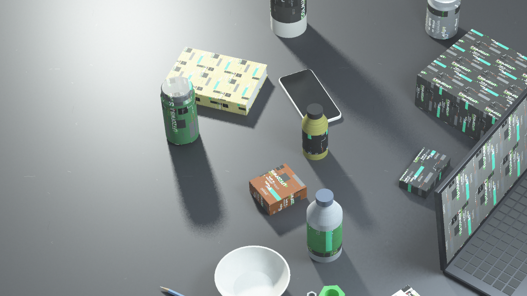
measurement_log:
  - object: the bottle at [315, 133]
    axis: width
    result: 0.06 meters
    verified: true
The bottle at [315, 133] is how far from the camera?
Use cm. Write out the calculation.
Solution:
Physical size = 6.0 cm (your figure)
Opposite edges: (302, 131), (327, 131)
Size in pixels = 327 − 302 = 25 px
Focal length ≈ 1150 px
Depth = focal length × physical size / size in pixels = 1150 × 6.0 / 25 = 276.0 cm
